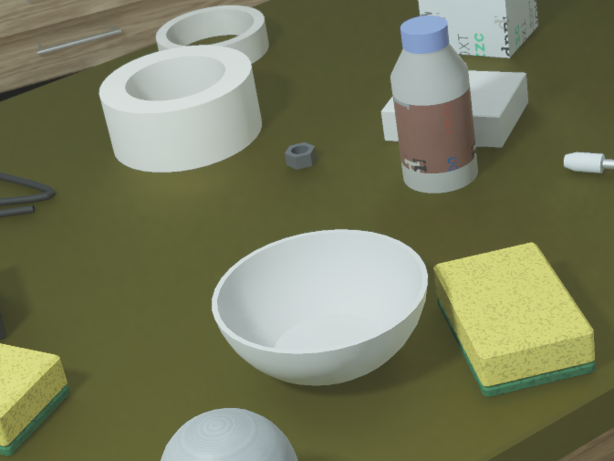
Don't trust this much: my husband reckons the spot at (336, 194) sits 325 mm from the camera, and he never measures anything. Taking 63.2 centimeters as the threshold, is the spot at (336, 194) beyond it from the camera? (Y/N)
Y
